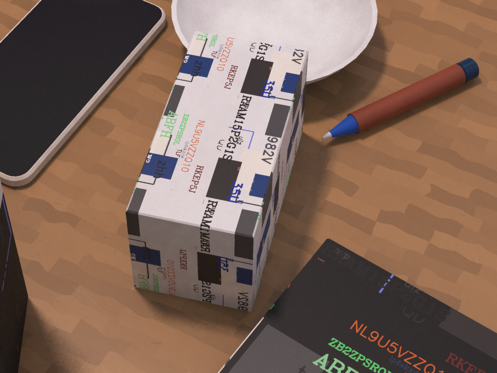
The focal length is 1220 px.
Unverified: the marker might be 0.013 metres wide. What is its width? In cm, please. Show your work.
Distance from the camera ≈ 71.3 cm
Edges: (395, 92), (404, 111)
Size in pixels = √((404 - 395)² + (111 - 92)²) = 21 px
Actual size = distance from the camera · size in pixels / focal length = 71.3 · 21 / 1220 = 1.2 cm
